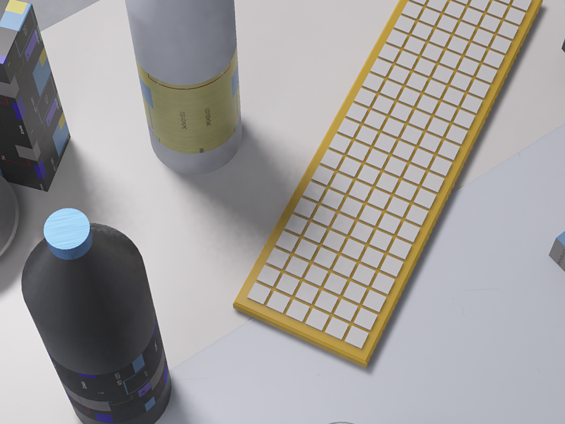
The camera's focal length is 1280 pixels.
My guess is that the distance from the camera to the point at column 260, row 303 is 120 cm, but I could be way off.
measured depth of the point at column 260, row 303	113.1 cm
